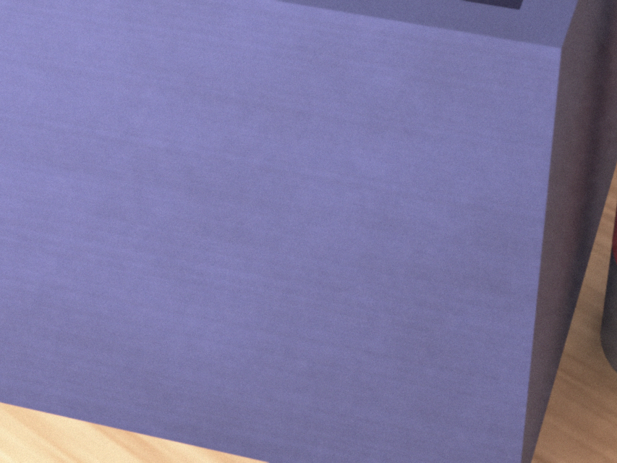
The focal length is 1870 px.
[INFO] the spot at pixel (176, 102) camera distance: 19.2 in
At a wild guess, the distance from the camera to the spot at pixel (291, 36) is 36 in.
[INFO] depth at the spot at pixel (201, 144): 19.4 in
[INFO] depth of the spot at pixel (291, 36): 18.2 in
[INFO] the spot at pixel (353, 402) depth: 21.3 in
